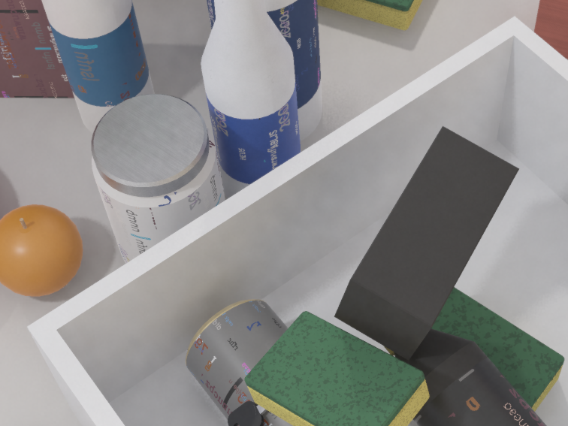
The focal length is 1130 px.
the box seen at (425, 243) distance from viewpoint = 62.9 cm
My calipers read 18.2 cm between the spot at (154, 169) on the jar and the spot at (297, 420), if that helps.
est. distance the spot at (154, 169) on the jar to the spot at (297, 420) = 18.2 cm
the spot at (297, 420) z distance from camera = 63.5 cm
